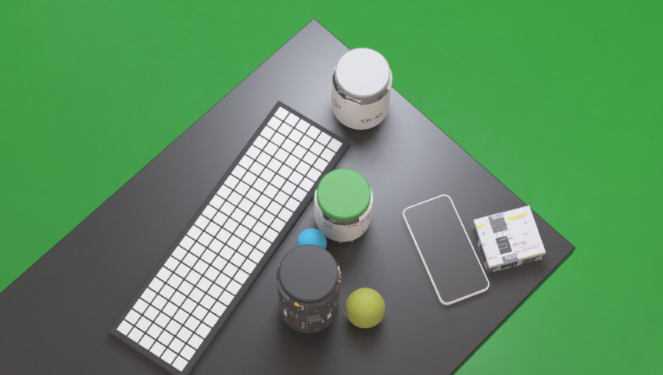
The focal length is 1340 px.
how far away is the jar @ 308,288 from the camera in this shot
177 cm
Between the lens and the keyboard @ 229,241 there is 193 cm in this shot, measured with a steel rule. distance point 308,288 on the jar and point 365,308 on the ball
12 cm
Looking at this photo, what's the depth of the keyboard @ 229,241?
193 cm
